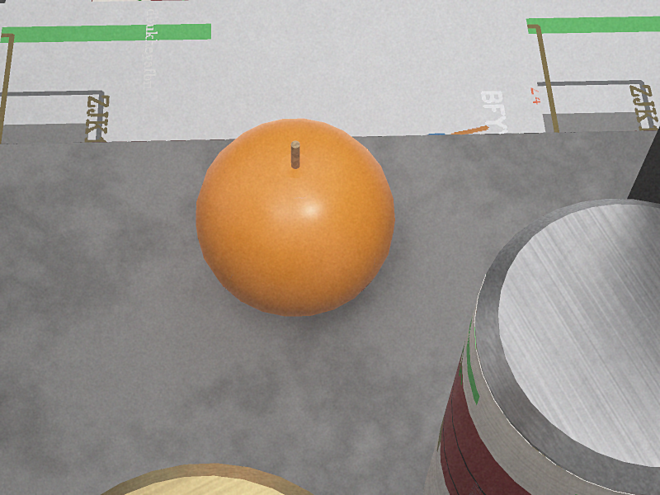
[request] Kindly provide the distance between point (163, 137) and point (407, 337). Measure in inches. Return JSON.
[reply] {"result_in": 4.4}
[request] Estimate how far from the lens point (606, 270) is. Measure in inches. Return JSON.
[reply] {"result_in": 9.2}
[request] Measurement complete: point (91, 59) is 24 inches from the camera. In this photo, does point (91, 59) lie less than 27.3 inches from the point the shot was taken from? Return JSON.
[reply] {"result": true}
